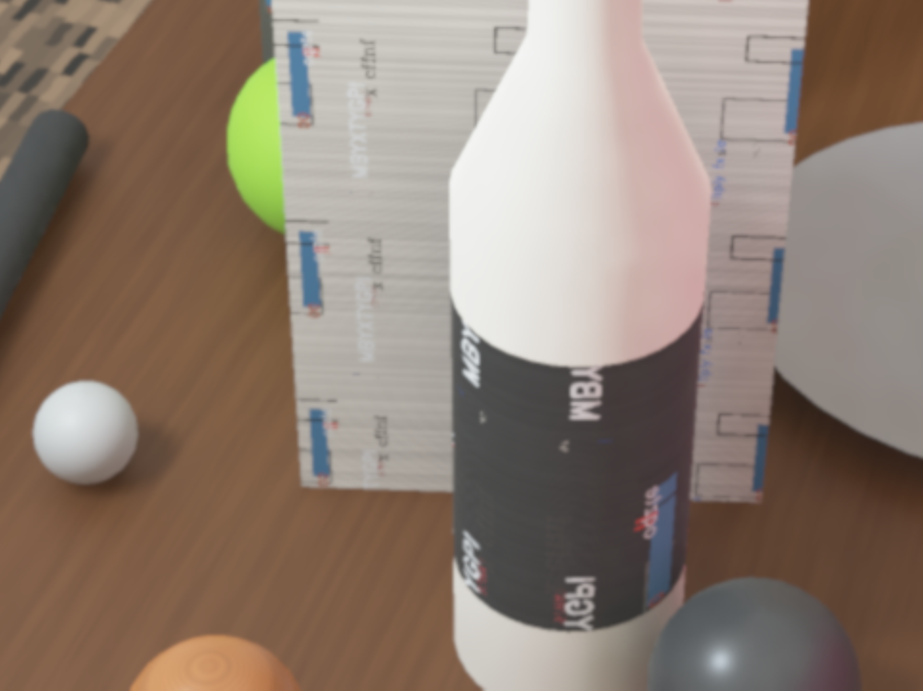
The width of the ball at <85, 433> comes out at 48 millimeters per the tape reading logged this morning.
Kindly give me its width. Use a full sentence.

The ball at <85, 433> measures 48 millimeters across.

